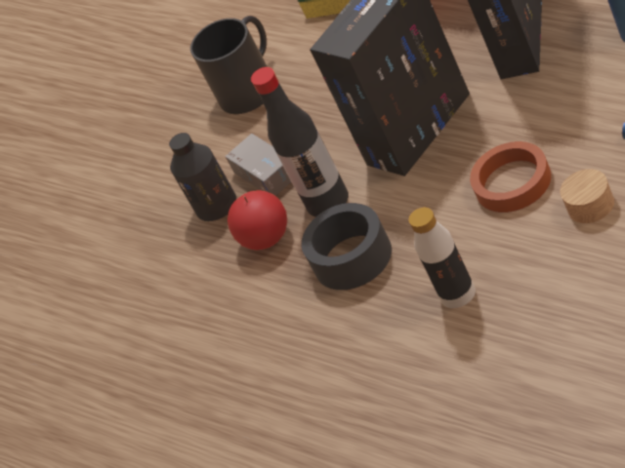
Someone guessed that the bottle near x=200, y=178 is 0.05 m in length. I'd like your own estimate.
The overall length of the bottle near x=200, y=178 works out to 0.13 m.
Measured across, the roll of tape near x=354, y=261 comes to 0.1 m.
